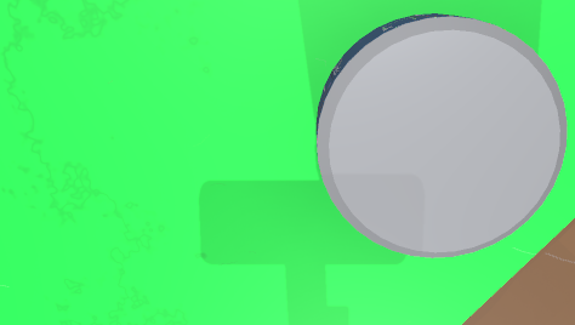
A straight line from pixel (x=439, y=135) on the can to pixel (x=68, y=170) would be 0.15 m long.
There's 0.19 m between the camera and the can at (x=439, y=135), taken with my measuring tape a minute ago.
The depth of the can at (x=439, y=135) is 0.19 m.
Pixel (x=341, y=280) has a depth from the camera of 0.24 m.
